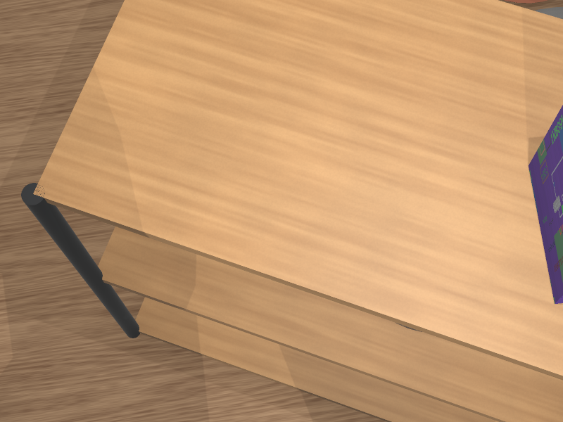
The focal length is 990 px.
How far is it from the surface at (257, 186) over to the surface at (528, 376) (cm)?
20.7
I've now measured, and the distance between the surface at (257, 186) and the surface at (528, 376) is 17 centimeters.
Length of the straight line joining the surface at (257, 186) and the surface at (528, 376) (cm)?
17
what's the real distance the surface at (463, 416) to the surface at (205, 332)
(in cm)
15.3
